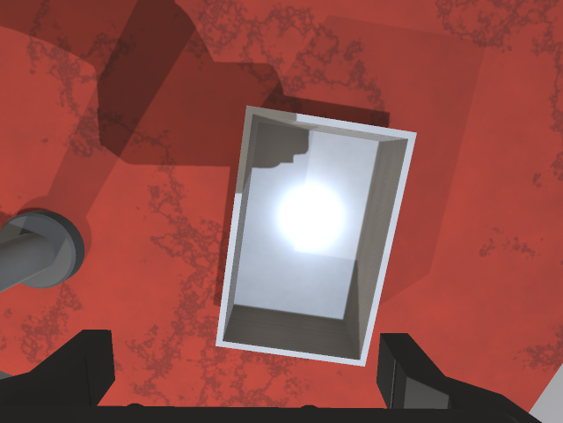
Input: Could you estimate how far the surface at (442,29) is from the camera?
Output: 0.344 m
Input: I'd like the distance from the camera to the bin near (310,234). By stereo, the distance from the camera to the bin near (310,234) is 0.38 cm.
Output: It looks closer to 0.38 m, so I'd double-check that 0.38 cm.
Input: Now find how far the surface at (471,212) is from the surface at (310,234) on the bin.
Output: 0.192 m
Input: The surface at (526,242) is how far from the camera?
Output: 0.386 m
